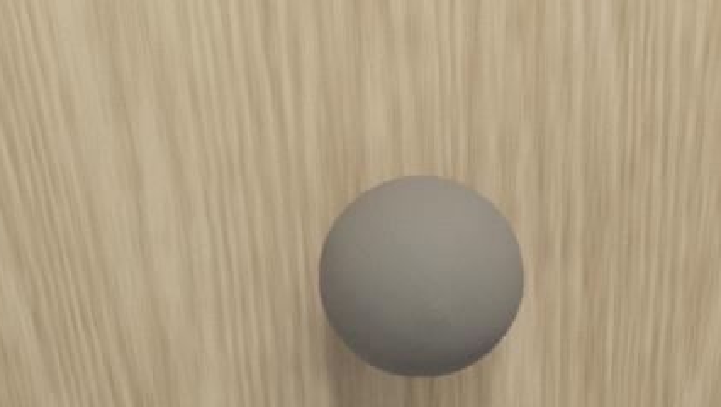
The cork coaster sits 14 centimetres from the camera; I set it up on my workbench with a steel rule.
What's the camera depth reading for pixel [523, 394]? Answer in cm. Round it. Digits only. 19
